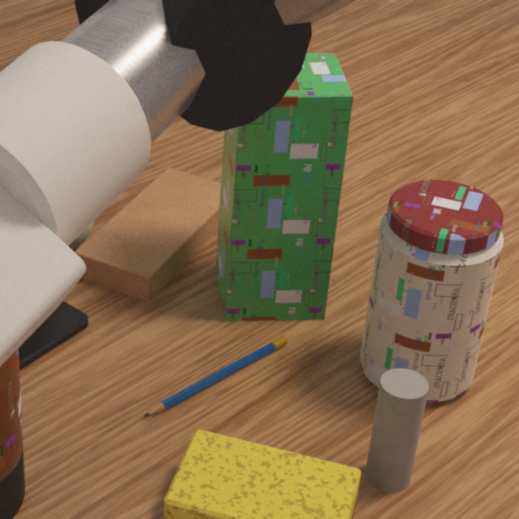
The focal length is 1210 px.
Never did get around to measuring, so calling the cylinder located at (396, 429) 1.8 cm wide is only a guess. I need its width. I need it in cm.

Close to 2.9 cm.

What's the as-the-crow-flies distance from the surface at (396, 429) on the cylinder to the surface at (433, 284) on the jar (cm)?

That's roughly 10.4 cm.

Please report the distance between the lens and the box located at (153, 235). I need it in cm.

Estimated at 100.2 cm.

